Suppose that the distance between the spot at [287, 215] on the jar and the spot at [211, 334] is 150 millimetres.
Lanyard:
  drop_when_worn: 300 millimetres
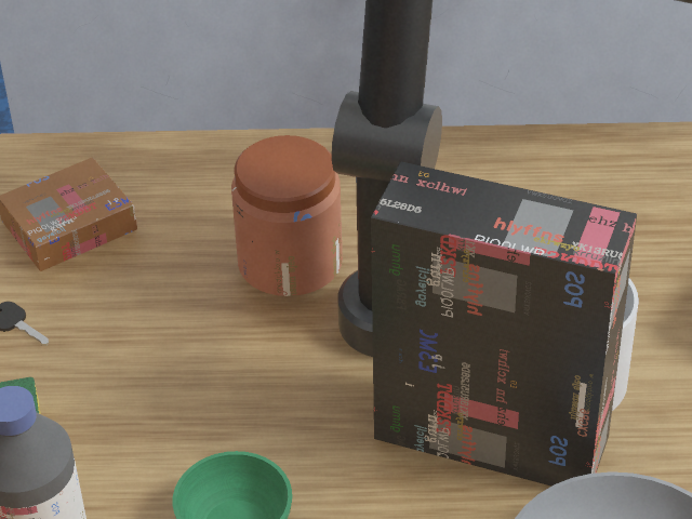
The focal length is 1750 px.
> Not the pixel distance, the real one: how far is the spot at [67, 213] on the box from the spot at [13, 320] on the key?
138 millimetres
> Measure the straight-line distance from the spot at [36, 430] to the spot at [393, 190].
362 millimetres
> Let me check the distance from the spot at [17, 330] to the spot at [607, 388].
615 millimetres
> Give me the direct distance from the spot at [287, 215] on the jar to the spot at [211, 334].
150 millimetres
